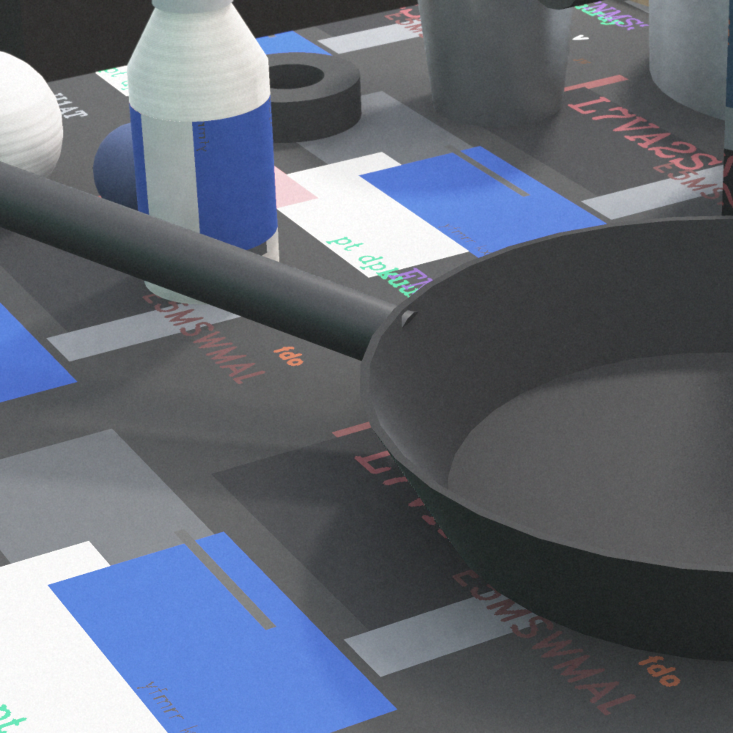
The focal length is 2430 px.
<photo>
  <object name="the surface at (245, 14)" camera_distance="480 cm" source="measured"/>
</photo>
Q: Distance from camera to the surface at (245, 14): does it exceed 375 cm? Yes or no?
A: yes
